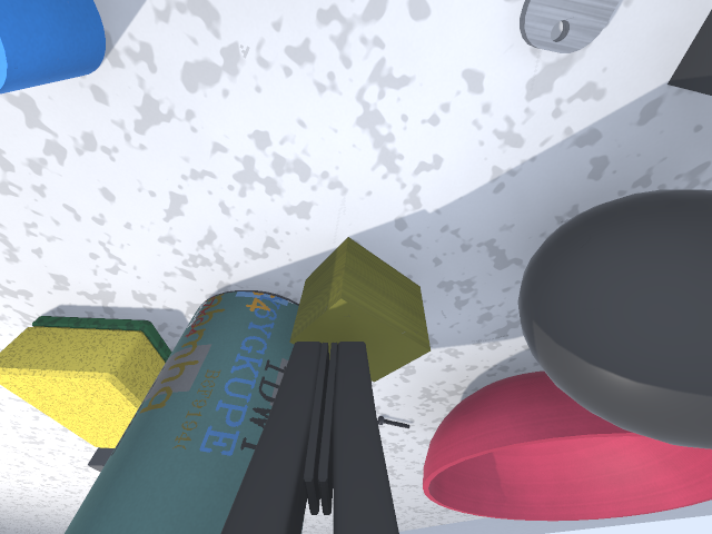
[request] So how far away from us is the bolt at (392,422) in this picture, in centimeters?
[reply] 21 centimetres
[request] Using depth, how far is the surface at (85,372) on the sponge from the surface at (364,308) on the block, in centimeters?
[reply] 13 centimetres
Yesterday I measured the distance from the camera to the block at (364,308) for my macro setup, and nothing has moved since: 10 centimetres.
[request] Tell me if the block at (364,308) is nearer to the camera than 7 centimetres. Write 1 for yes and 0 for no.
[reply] 0
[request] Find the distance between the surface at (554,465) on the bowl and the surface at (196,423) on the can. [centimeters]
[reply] 25 centimetres
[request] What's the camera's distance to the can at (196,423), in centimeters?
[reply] 9 centimetres
